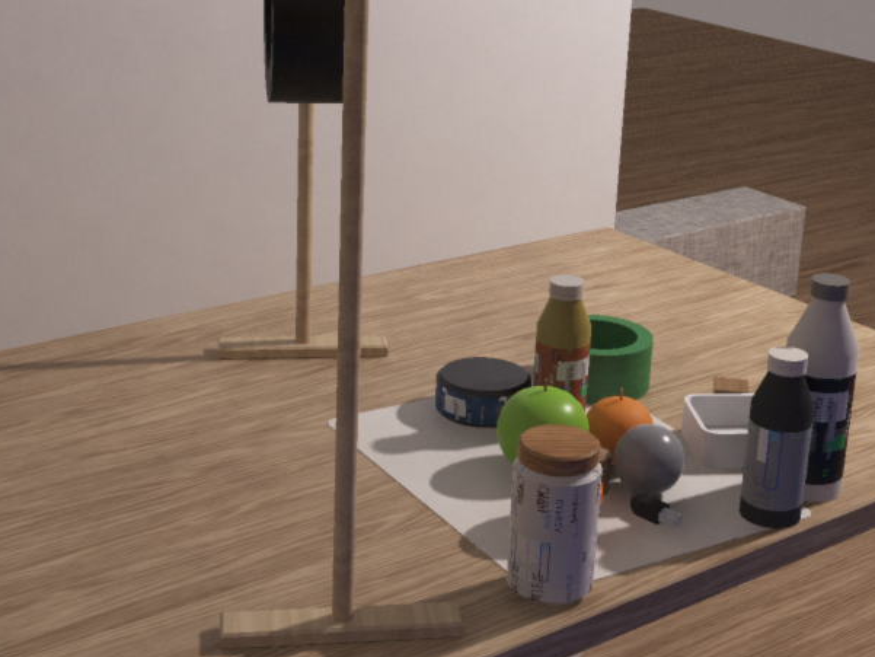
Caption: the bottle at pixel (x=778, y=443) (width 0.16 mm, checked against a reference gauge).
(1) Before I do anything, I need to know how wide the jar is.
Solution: around 60 mm
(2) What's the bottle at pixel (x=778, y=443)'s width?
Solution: That 0.16 mm doesn't fit this picture. I'd estimate 47 mm.
